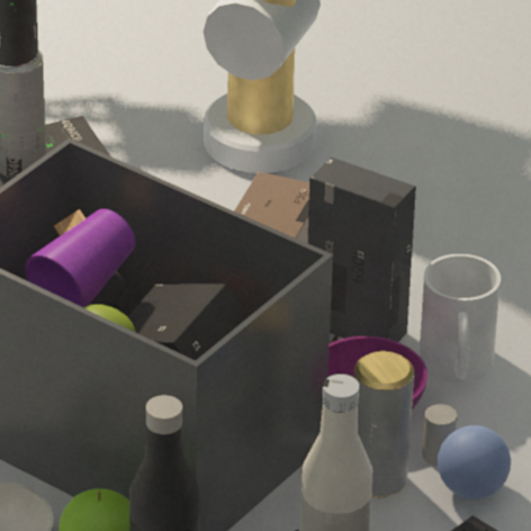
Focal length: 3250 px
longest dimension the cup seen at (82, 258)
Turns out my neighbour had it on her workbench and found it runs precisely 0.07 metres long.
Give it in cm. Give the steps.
True size = 7.0 cm (your figure)
No estimate is needed, so the answer is 7.0 cm.
